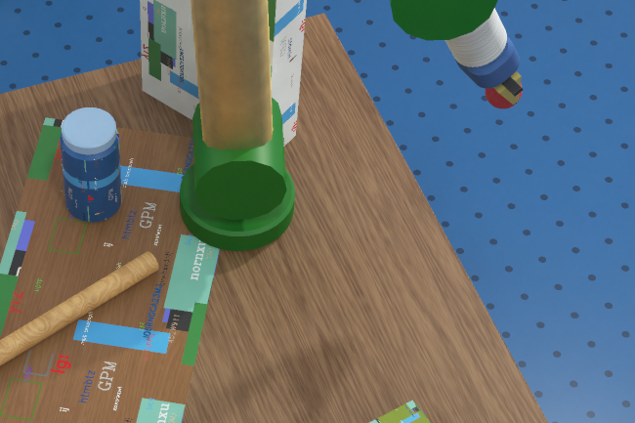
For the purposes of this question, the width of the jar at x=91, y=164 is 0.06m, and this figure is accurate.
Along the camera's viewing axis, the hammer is 1.81m out.
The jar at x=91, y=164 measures 0.06m across.
